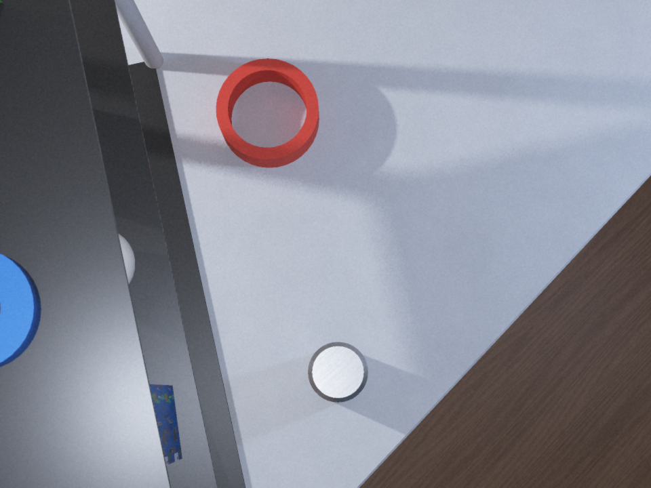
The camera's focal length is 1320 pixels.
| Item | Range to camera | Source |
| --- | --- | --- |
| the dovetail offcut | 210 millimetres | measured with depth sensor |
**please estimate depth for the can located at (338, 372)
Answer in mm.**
Approx. 1157 millimetres

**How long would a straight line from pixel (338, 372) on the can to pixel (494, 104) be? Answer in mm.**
Approx. 339 millimetres

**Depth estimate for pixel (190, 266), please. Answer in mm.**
Approx. 1298 millimetres

